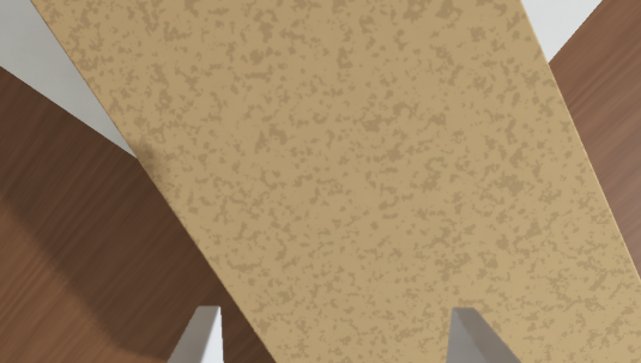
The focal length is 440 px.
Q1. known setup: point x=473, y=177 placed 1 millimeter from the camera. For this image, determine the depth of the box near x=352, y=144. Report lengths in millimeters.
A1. 138 millimeters

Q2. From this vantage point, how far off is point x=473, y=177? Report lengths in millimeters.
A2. It looks closer to 141 millimeters, so I'd double-check that 1 millimeter.

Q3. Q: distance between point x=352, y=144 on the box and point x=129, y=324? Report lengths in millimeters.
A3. 156 millimeters

